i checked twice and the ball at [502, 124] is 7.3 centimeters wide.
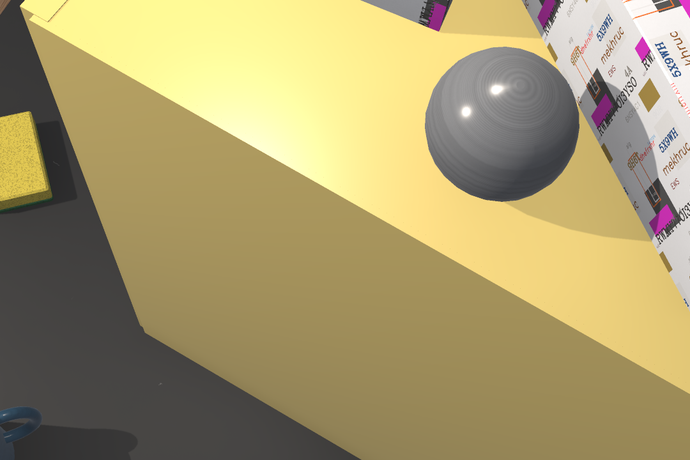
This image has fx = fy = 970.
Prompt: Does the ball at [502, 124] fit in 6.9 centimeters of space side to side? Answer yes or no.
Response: no

